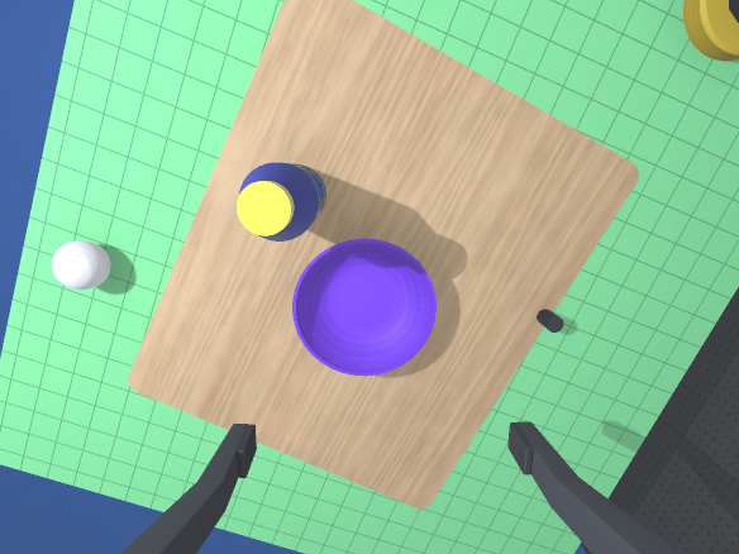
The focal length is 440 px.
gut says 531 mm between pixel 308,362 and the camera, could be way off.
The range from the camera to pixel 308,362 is 429 mm.
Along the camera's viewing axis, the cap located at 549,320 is 402 mm out.
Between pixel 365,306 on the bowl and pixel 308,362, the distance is 81 mm.
